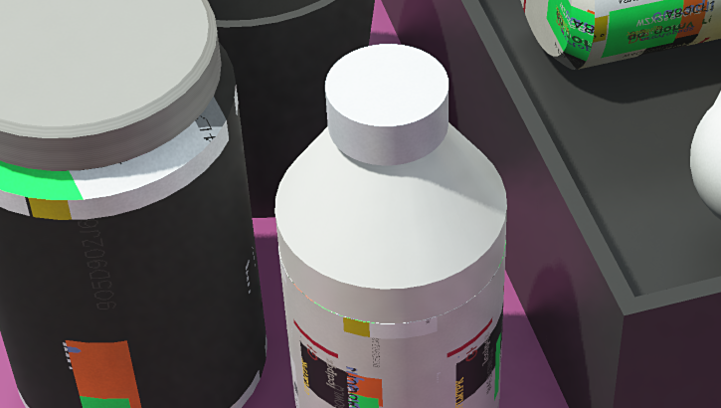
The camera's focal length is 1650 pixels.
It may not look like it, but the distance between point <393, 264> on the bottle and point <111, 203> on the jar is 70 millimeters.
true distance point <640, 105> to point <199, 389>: 200 millimeters.
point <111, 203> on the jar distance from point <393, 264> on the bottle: 70 millimeters.
